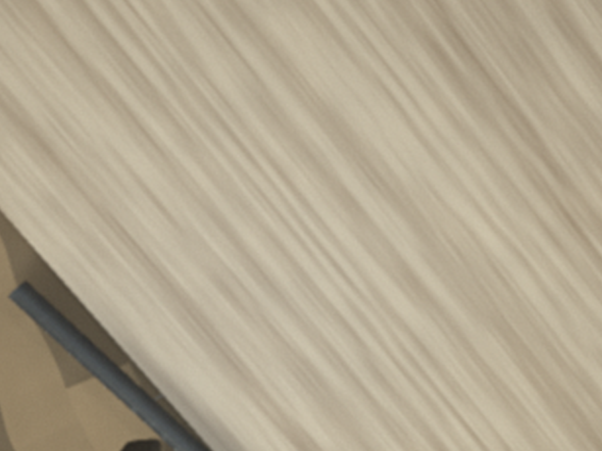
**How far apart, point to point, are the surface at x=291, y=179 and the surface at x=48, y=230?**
roughly 6.3 cm

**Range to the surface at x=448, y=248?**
roughly 23.3 cm

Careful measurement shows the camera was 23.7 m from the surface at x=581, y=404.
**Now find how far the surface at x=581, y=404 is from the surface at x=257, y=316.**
roughly 9.7 cm

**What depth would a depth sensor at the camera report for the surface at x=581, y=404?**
About 23.7 cm, going by the photo. Is 23.7 m a typo?

